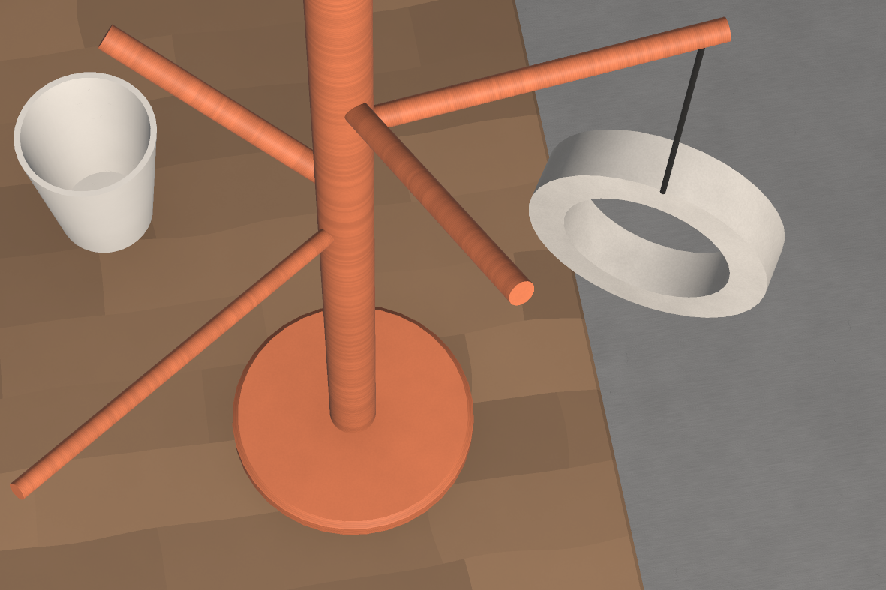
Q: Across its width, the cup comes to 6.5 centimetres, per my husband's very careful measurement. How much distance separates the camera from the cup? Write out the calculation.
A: Physical size ≈ 6.5 cm (your figure)
Edges: (18, 158), (155, 165)
Size in the image = sqrt((155 - 18)^2 + (165 - 158)^2) = 137 px
Focal length ≈ 1990 px
Depth = focal length * physical size / size in the image = 1990 * 6.5 / 137 = 94.4 cm
